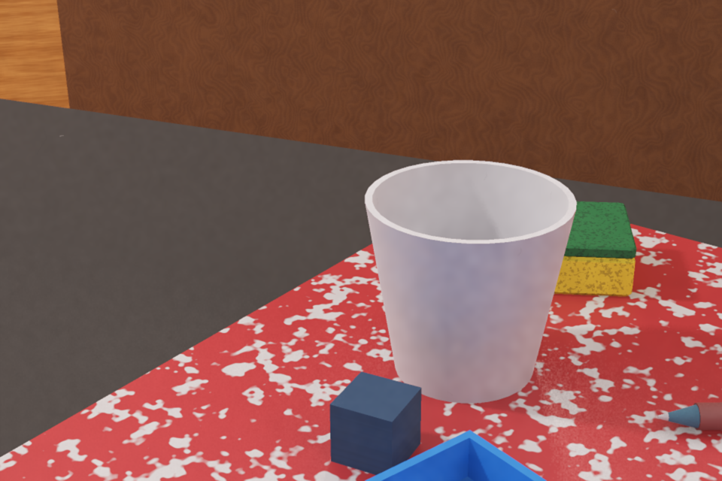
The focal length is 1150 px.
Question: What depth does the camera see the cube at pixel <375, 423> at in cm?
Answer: The camera is separated from the cube at pixel <375, 423> by 43.1cm.

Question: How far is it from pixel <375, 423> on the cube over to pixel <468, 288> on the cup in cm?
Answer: A straight line from pixel <375, 423> on the cube to pixel <468, 288> on the cup would be 6.5cm long.

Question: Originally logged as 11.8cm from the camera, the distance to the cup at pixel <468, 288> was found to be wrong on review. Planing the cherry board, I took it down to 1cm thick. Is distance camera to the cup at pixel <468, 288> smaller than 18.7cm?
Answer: No

